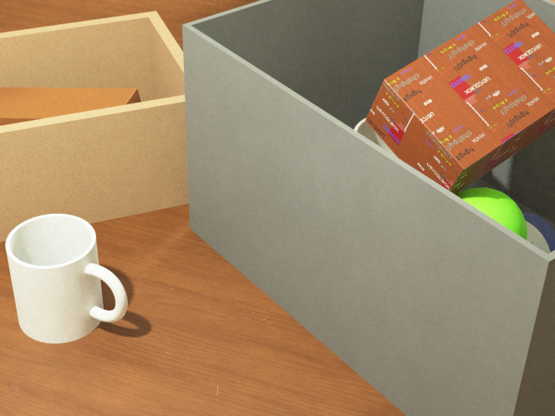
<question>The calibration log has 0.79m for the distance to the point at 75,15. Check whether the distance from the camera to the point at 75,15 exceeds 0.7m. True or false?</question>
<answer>true</answer>
